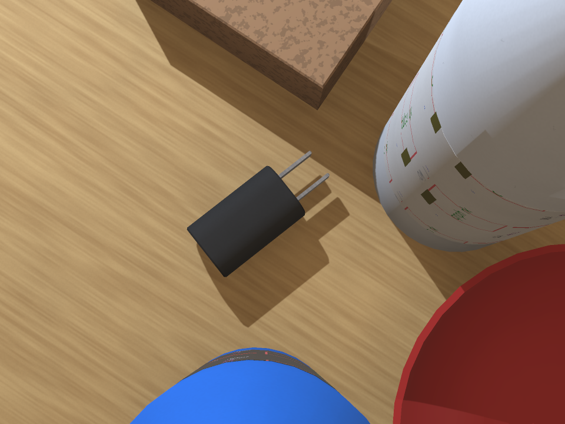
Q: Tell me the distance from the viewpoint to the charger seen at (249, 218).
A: 39.7 centimeters
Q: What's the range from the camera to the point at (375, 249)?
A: 41.9 centimeters
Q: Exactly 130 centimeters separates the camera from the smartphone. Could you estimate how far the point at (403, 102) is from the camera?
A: 34 centimeters
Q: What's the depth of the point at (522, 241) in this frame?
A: 42.1 centimeters
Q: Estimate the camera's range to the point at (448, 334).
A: 38.9 centimeters
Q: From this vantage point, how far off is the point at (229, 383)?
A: 21.9 centimeters
